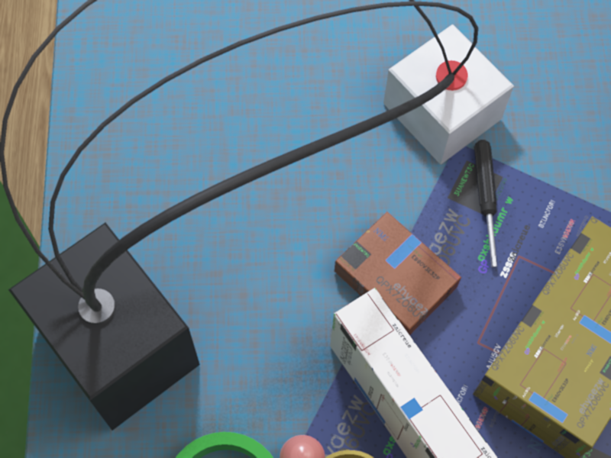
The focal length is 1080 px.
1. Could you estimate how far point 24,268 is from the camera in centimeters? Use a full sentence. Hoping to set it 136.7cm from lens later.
The range from the camera to point 24,268 is 161.9cm.
